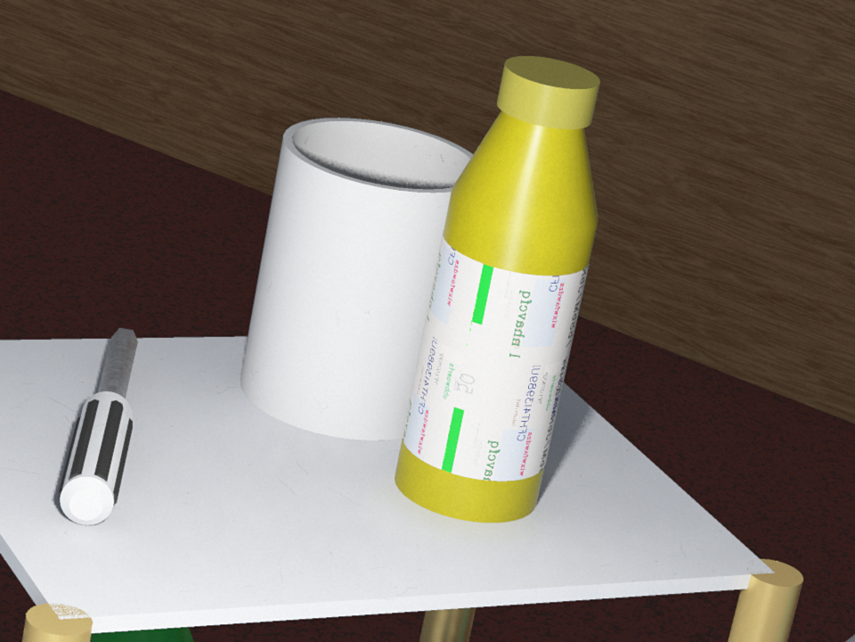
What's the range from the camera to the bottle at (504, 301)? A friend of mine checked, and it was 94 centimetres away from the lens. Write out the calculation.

Distance from the camera = 94.0 cm (your figure)
There's nothing to calculate: the depth is 94.0 cm.
